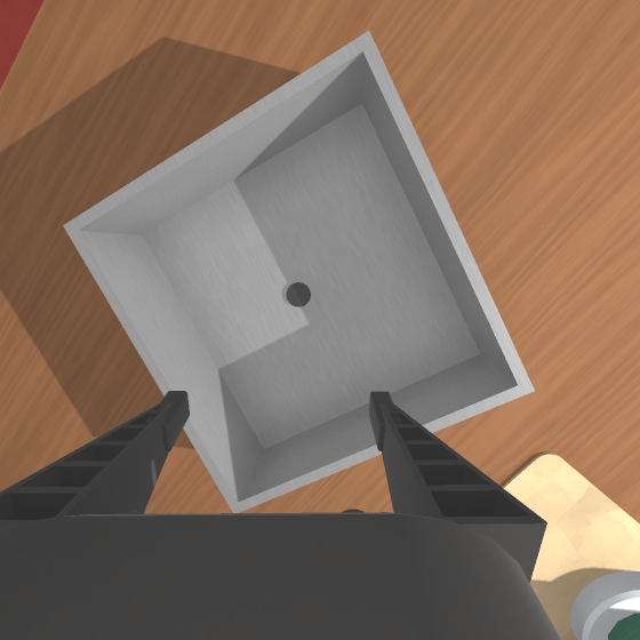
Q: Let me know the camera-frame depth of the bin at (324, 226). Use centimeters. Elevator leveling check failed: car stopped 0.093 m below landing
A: approximately 27.6 centimetres
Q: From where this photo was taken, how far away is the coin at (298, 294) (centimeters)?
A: approximately 28.5 centimetres
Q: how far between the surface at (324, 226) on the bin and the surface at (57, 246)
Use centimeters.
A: approximately 22.2 centimetres
